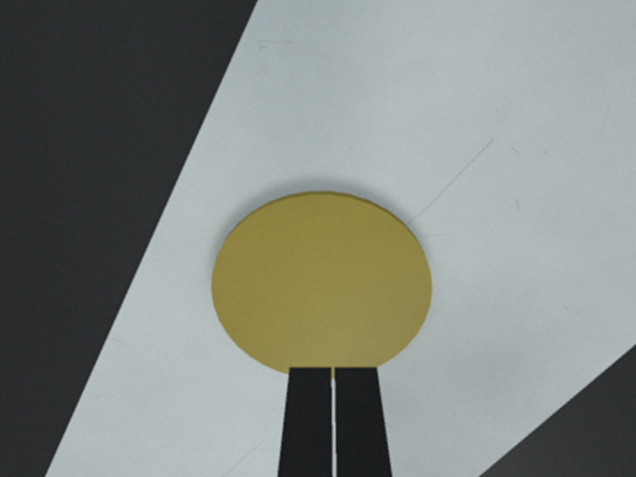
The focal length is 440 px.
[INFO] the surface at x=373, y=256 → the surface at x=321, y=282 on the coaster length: 2.4 cm.
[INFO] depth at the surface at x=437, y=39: 14.6 cm.
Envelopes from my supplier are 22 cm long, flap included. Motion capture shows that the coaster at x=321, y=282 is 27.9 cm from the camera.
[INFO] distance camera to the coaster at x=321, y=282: 27.9 cm.
